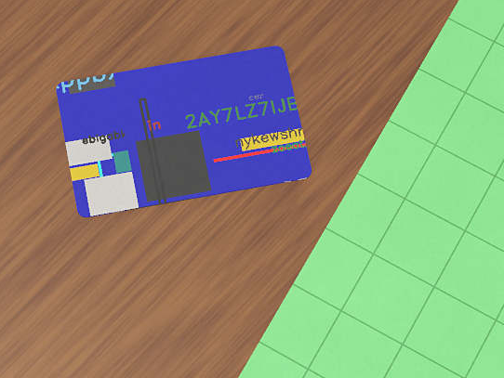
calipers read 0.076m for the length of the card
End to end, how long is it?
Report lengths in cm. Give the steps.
True span: about 7.6 cm (from the question)
Answer: 7.6 cm
